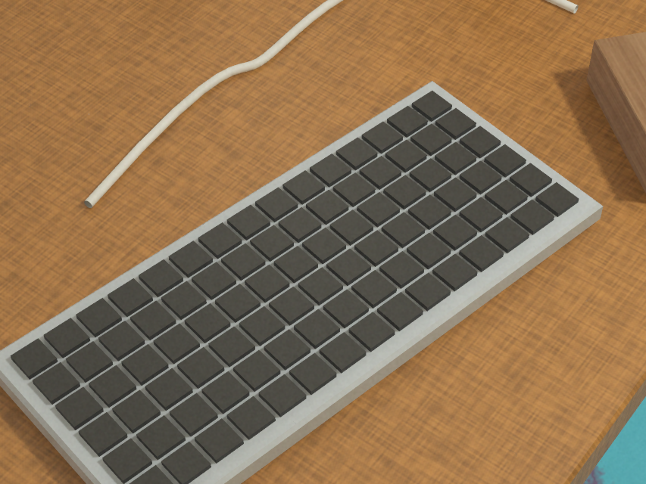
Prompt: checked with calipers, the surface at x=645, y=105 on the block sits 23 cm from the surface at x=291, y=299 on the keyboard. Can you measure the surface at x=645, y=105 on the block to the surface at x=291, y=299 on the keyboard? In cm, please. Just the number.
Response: 23

